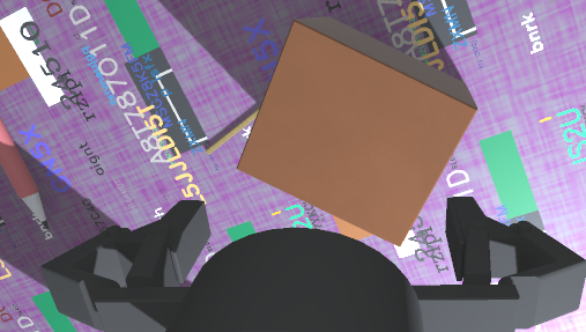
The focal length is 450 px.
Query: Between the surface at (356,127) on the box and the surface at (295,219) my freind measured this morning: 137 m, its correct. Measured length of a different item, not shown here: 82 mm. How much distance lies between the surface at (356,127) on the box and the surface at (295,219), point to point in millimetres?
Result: Roughly 137 mm. The 137 m figure must have the wrong number or unit.
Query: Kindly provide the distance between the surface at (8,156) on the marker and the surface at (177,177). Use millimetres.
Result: 127 mm.
